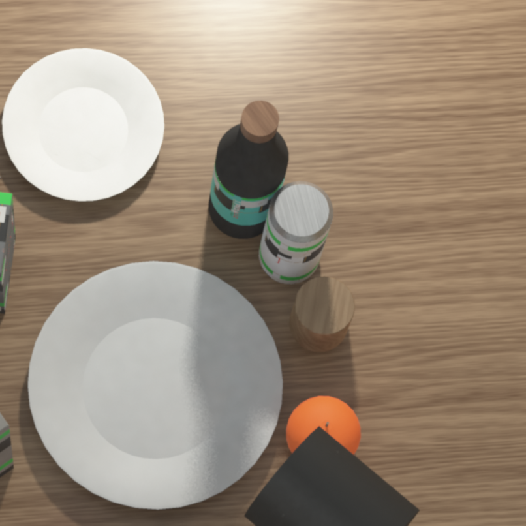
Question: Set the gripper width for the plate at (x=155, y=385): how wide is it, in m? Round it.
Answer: 0.2

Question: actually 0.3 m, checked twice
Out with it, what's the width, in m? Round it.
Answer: 0.3

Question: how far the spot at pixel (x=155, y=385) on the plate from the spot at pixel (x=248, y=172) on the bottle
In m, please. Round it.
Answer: 0.3

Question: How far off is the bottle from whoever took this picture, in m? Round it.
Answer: 2.9

